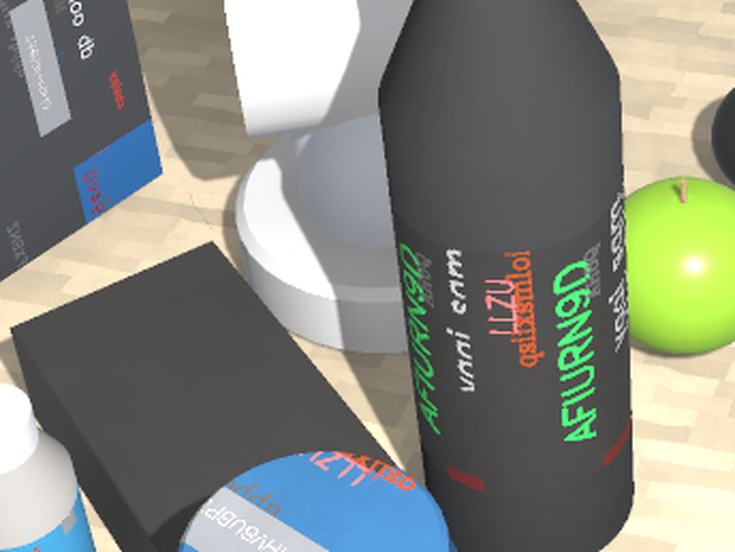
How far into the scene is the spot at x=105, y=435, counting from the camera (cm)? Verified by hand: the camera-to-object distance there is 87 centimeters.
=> 87 centimetres
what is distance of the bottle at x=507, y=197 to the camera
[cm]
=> 73.7 centimetres
